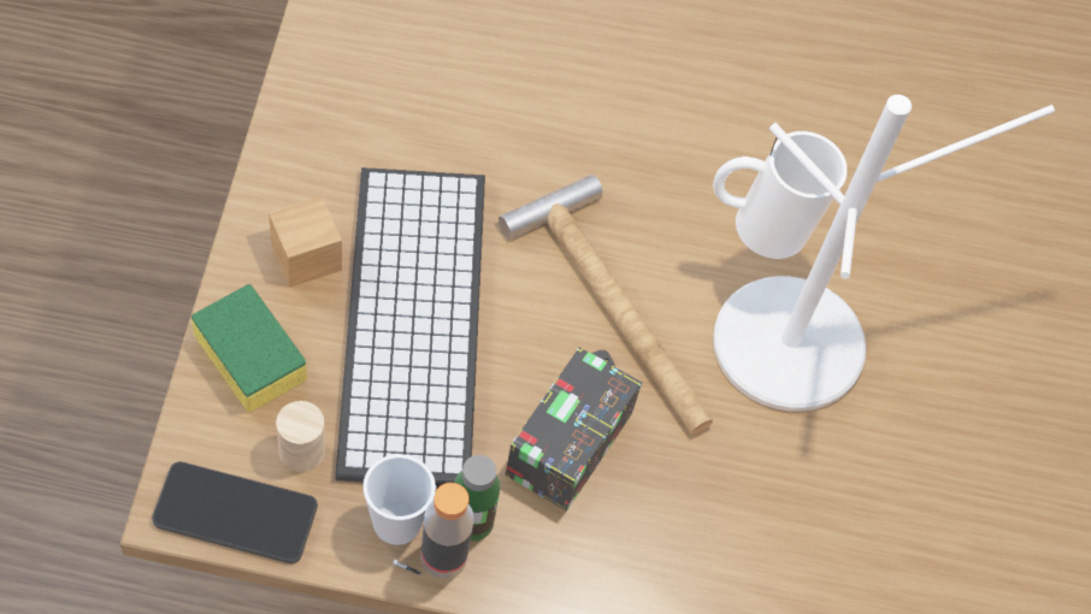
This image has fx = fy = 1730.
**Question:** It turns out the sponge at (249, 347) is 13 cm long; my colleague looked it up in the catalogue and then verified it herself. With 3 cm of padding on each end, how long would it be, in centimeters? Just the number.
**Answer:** 19

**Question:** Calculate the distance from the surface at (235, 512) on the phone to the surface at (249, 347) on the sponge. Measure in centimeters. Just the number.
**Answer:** 19

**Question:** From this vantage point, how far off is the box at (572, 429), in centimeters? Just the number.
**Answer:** 185

